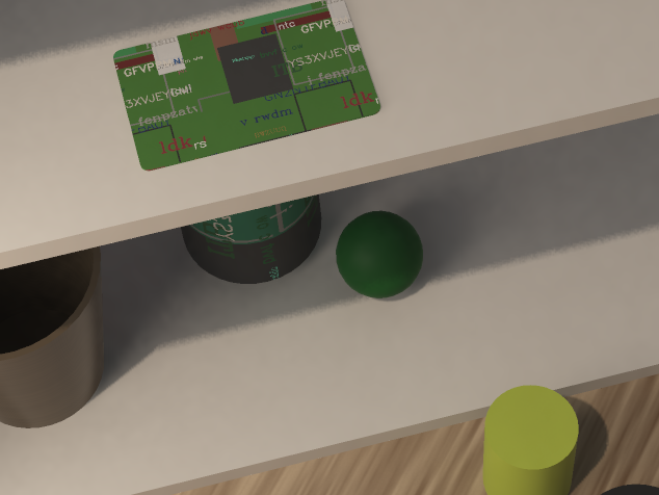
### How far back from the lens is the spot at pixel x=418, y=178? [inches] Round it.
34 in.

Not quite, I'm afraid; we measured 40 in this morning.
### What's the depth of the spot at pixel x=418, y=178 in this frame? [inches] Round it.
40 in.

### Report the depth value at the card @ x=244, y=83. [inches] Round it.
29 in.

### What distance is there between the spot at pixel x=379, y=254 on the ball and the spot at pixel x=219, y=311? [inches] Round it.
4 in.

